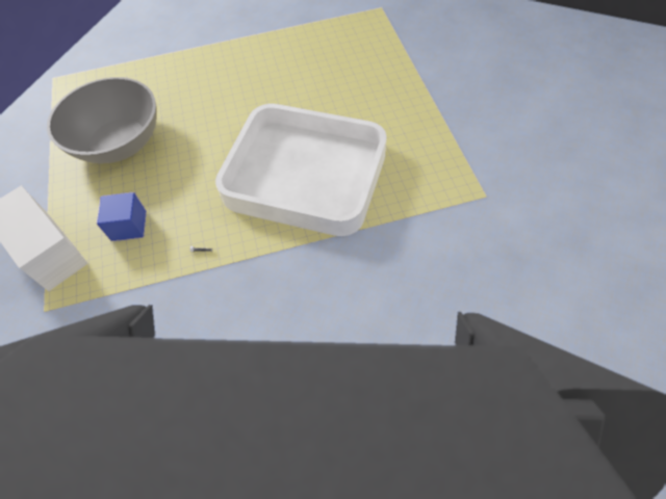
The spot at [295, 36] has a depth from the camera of 61.6cm.
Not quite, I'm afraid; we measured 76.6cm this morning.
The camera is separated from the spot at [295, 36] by 76.6cm.
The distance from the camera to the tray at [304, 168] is 62.2cm.
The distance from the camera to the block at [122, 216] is 55.3cm.
